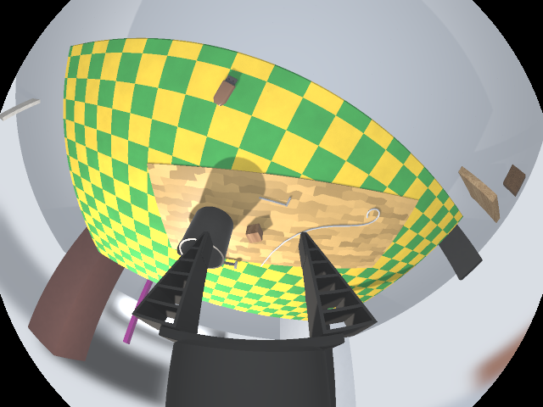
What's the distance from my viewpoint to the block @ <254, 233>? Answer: 12 in.
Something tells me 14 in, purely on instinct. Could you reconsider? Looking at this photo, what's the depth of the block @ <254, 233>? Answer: 12 in.
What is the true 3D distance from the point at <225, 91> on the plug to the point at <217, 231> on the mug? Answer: 8 in.
